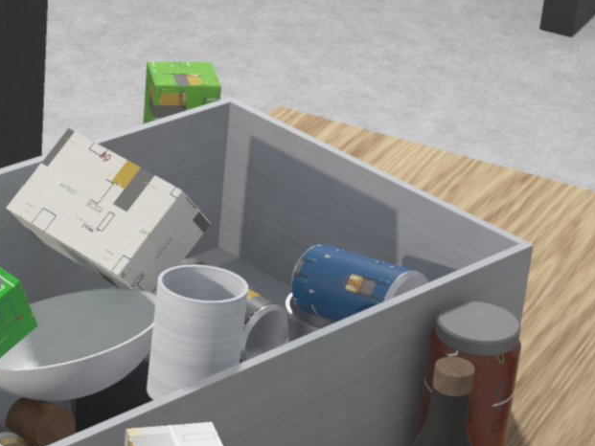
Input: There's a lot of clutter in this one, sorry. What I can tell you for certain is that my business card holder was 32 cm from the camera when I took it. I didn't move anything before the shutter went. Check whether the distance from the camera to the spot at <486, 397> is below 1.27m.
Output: no
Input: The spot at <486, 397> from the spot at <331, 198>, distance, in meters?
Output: 0.34
